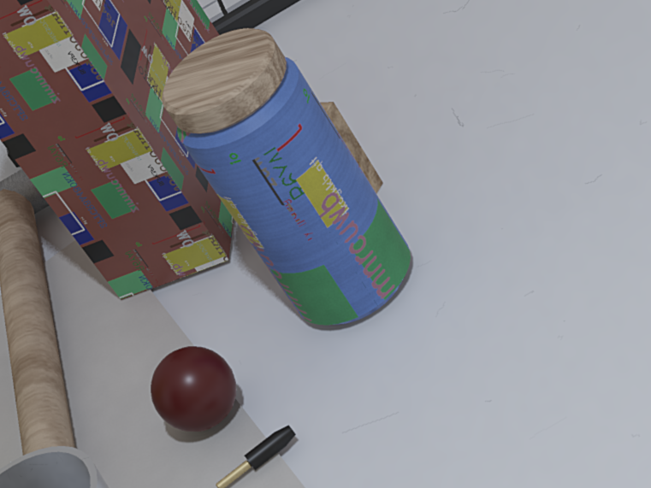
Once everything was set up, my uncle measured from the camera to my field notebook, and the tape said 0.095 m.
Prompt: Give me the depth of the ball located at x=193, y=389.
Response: 0.863 m

